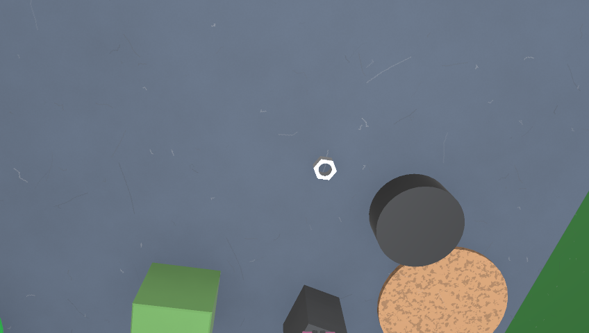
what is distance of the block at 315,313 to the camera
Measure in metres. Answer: 0.283
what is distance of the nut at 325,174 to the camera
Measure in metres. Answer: 0.278
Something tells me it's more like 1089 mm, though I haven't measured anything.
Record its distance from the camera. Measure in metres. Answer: 0.278
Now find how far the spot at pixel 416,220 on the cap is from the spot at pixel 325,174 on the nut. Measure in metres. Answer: 0.063
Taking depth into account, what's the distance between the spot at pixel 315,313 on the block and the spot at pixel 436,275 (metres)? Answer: 0.091
